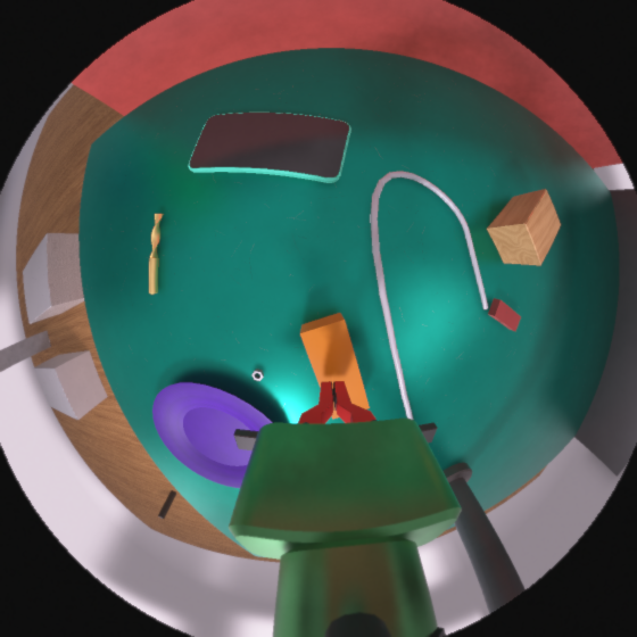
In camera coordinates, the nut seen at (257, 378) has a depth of 192 millimeters.
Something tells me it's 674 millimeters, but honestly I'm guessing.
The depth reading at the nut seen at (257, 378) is 192 millimeters.
